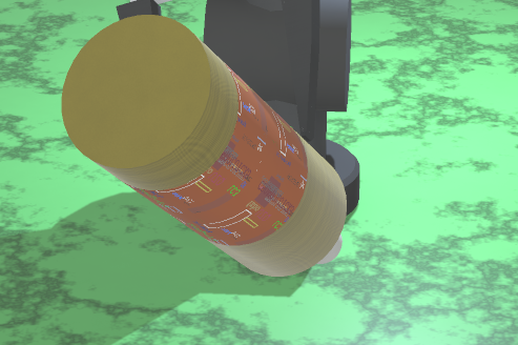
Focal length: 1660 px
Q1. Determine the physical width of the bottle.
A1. Approximately 85 mm.

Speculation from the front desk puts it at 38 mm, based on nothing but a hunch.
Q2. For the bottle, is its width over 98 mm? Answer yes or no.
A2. No.

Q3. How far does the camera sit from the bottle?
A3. Approximately 888 mm.

